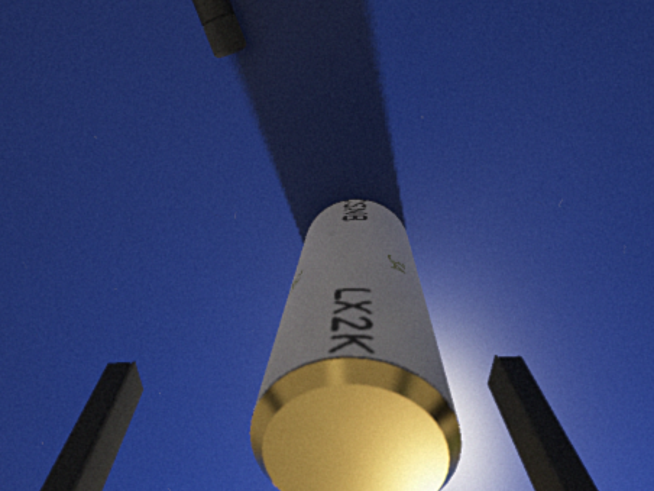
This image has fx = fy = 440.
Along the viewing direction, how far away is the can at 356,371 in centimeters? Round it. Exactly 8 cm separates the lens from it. 8 cm
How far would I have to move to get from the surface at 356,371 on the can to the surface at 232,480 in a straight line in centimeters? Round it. 20 cm
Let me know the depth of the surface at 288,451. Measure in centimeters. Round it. 9 cm
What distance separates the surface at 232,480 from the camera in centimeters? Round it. 24 cm
